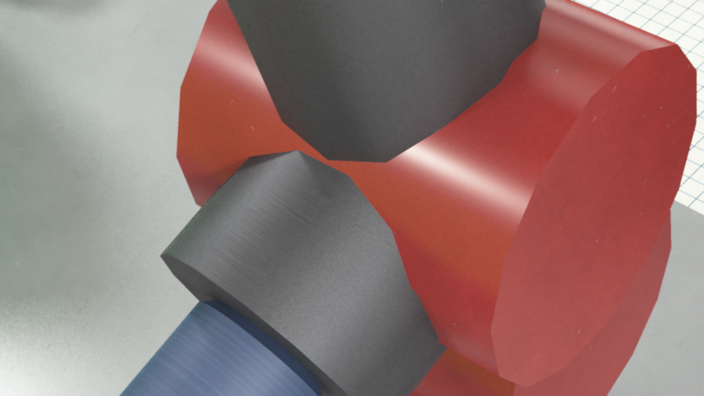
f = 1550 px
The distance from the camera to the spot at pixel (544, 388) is 470 millimetres.
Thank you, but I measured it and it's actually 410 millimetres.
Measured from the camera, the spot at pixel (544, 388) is 410 millimetres away.
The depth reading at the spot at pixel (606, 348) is 436 millimetres.
